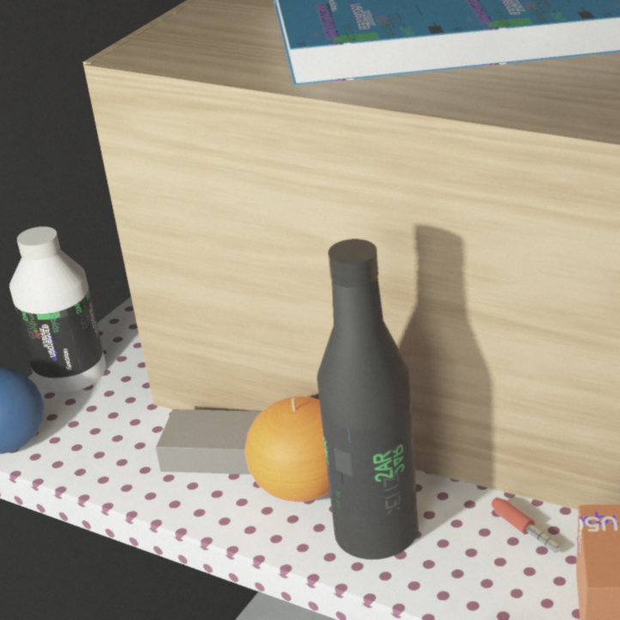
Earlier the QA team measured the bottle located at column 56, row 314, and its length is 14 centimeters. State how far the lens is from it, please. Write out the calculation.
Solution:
Physical size ~ 14.0 cm (your figure)
Edges: (34, 228), (75, 390)
Size in the image = sqrt((75 - 34)**2 + (390 - 228)**2) = 167 px
Focal length ~ 1230 px
Depth = focal length * physical size / size in the image = 1230 * 14.0 / 167 = 103.1 cm
